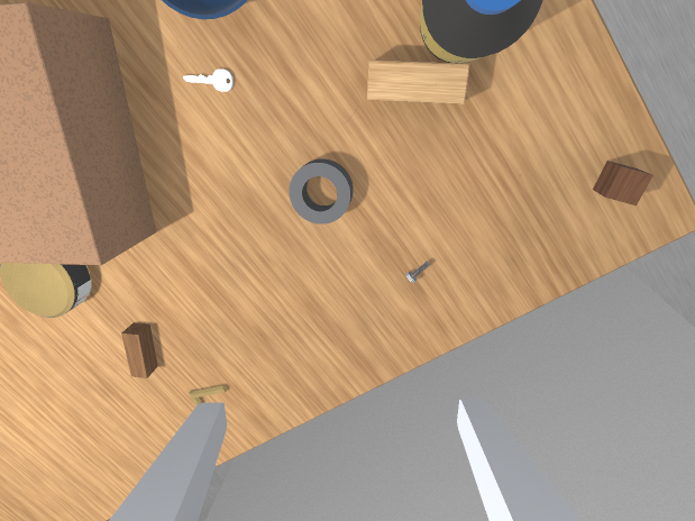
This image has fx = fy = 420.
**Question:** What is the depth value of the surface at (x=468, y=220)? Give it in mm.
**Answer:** 387 millimeters.

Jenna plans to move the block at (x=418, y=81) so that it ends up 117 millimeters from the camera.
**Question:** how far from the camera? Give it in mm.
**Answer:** 323 millimeters.

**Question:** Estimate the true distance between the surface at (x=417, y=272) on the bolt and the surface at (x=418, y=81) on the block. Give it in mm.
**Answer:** 170 millimeters.

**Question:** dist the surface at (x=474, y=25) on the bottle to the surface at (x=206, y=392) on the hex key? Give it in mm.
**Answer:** 467 millimeters.

